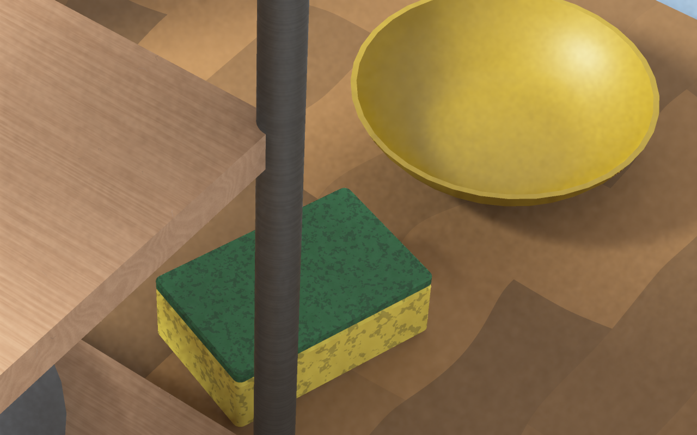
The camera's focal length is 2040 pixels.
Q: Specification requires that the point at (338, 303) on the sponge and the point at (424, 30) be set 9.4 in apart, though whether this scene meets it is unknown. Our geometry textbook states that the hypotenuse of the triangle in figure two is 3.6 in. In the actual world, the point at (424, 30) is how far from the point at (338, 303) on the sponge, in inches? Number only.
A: 8.2
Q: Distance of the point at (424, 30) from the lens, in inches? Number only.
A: 42.1
